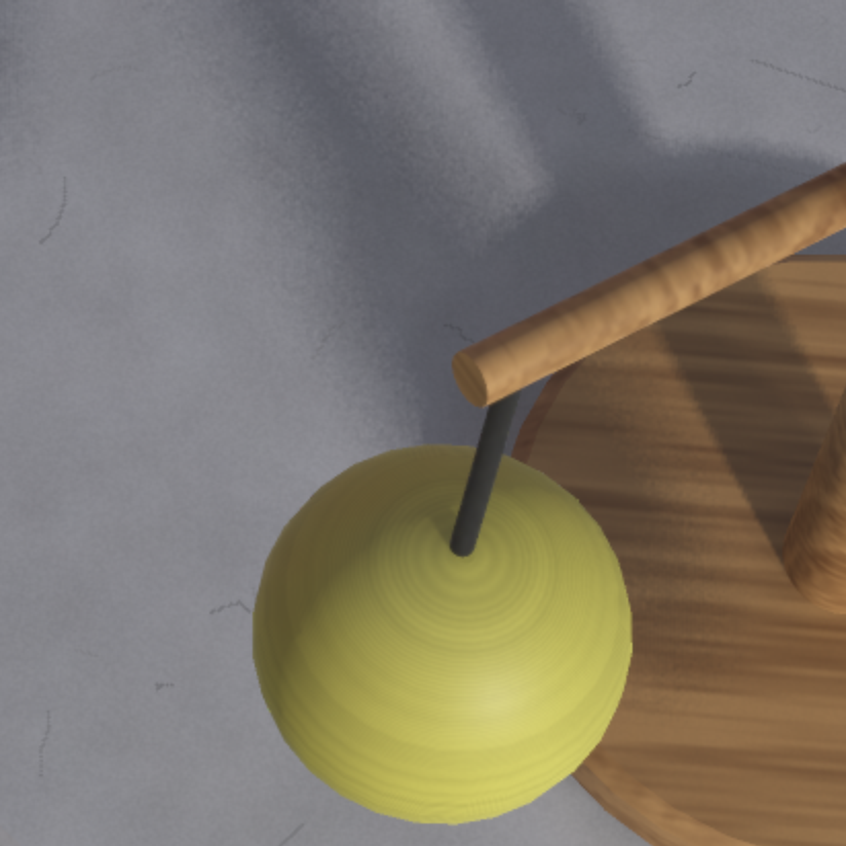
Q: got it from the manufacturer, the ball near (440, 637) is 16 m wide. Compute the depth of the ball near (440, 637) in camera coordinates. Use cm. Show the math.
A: 16 m can't be right, so I'll go by the picture.
Real size ~ 5.6 cm
Edges: (253, 633), (631, 633)
Size in pixels = 631 - 253 = 378 px
Focal length ~ 6040 px
Distance from the camera = focal length * real size / size in pixels = 6040 * 5.6 / 378 = 89.5 cm
